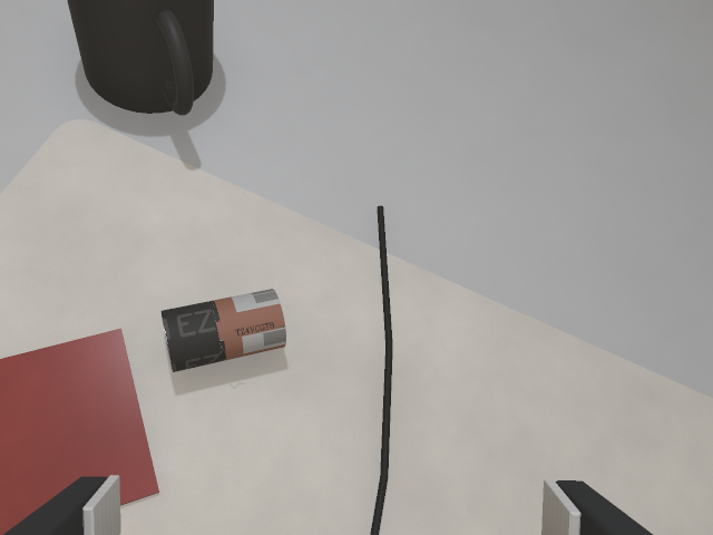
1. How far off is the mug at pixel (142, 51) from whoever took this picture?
347 mm
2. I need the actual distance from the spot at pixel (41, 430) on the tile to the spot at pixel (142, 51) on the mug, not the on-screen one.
218 mm
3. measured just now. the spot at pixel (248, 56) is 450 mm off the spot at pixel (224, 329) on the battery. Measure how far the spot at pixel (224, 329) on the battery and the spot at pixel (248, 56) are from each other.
450 mm
